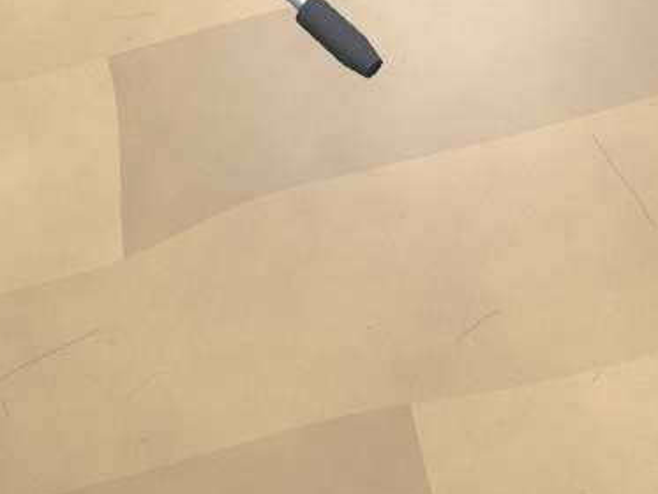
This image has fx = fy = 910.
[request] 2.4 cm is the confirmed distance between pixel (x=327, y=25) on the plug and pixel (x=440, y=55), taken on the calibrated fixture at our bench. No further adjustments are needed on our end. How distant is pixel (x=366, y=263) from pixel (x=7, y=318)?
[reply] 7.3 cm.
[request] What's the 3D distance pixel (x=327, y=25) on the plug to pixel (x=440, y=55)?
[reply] 2.4 cm.
